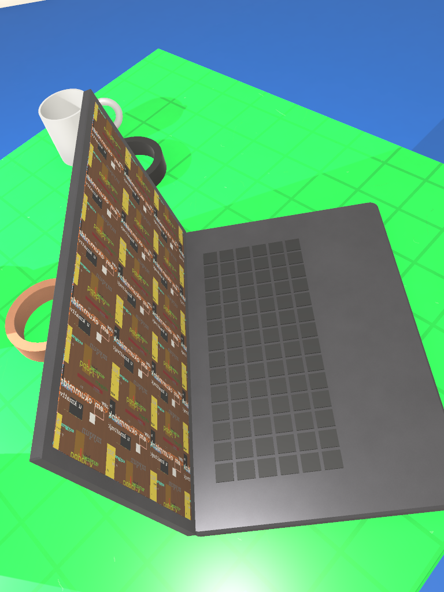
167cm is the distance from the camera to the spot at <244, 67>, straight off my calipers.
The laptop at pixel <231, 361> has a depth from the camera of 45cm.
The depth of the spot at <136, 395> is 35cm.
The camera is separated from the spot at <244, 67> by 167cm.
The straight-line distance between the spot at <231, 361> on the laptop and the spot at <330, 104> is 123cm.
